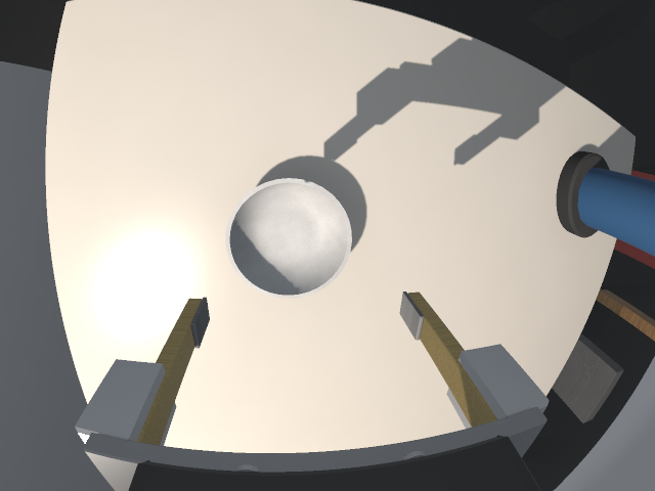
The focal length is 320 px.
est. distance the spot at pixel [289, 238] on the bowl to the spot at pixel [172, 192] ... 3.8 inches
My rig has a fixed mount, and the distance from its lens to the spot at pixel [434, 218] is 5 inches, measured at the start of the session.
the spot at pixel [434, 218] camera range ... 5 inches
